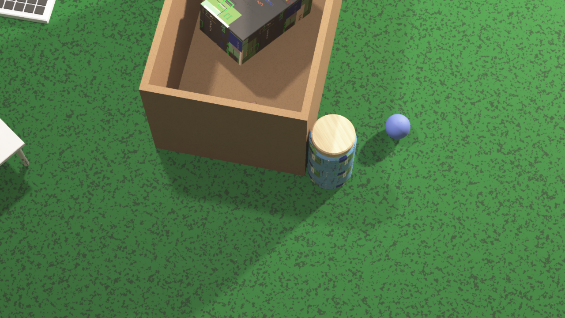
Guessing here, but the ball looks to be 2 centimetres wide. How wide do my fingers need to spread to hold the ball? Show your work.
Distance from the camera ≈ 174.1 cm
Opposite edges: (385, 126), (410, 126)
Size in the image = 410 - 385 = 25 px
Focal length ≈ 1030 px
Real size = distance from the camera · size in the image / focal length = 174.1 · 25 / 1030 = 4.2 cm
